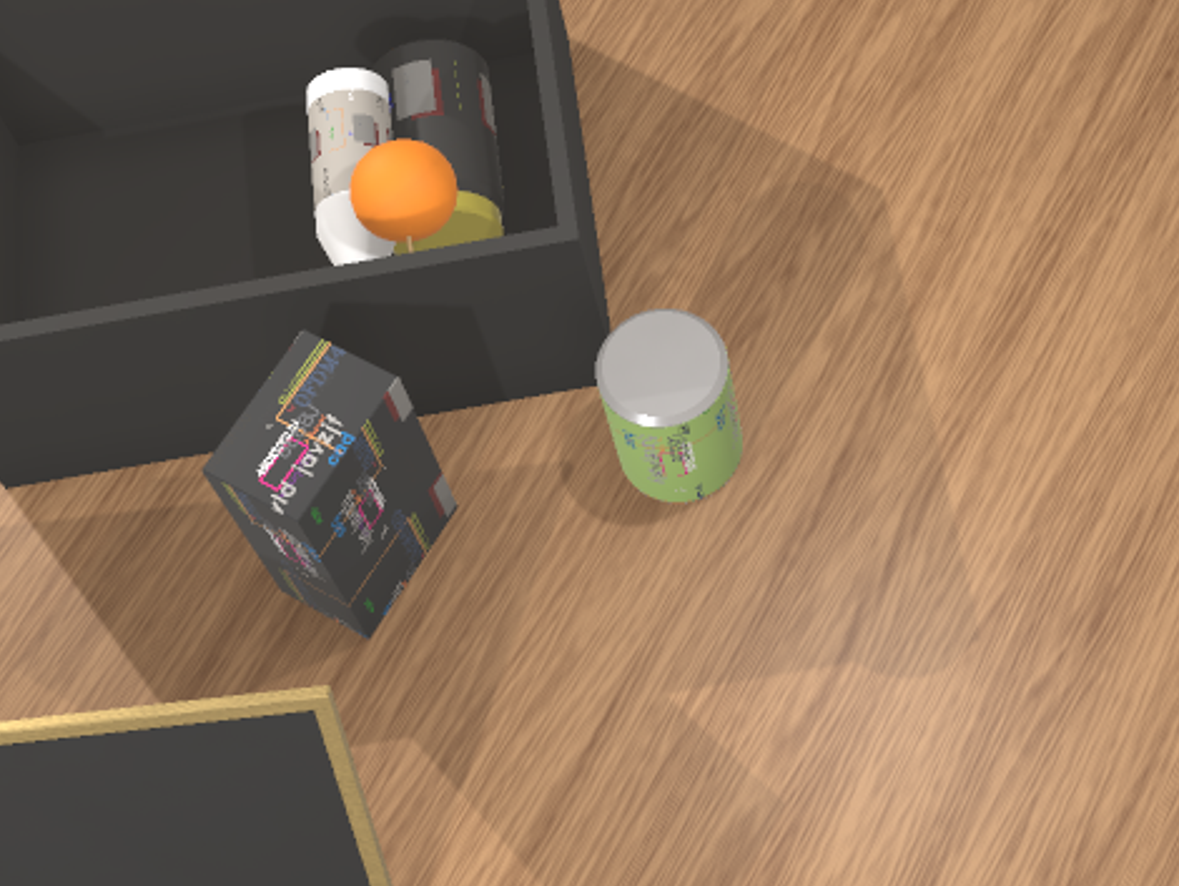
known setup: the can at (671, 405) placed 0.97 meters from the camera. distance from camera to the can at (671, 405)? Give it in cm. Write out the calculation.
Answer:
Depth ~ 97.0 cm, as given
Answer: 97.0 cm
